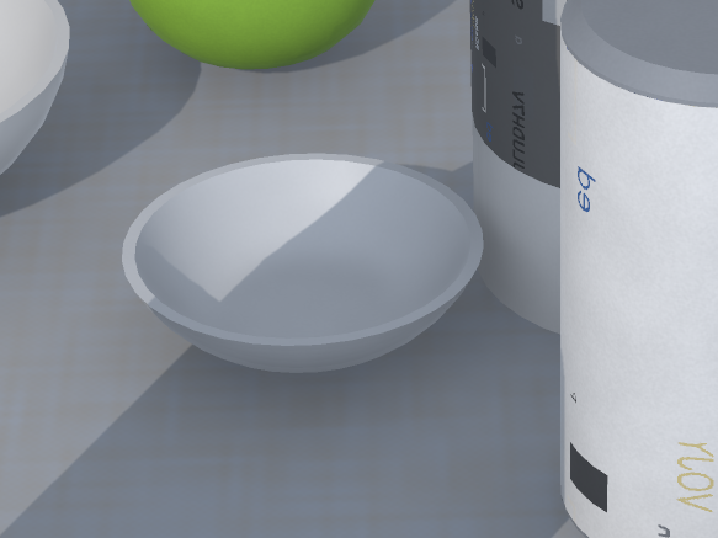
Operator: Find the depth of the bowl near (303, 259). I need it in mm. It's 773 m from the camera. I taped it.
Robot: It looks closer to 773 millimeters, so I'd double-check that 773 m.
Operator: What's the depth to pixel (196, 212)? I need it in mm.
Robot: 769 millimeters
